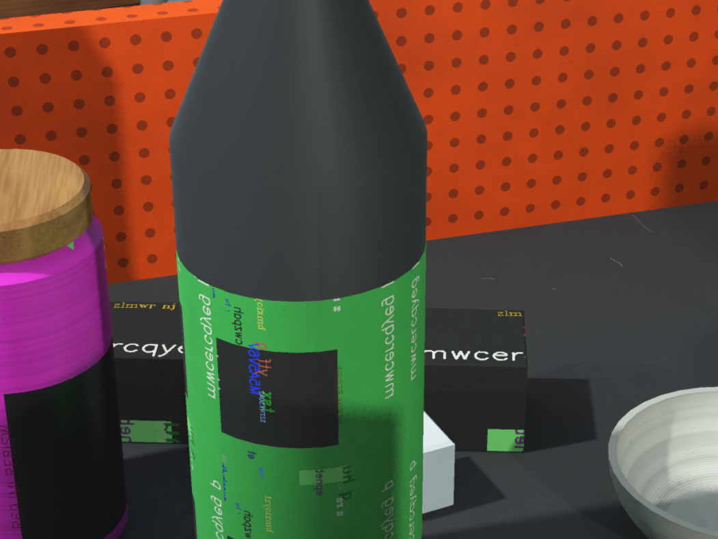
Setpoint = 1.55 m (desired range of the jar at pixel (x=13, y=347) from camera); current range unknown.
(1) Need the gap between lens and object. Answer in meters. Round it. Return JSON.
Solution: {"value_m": 0.54}
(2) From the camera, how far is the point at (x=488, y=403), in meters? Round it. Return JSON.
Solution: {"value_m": 0.65}
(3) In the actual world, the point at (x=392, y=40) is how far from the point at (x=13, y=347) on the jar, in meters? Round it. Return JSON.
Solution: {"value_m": 0.3}
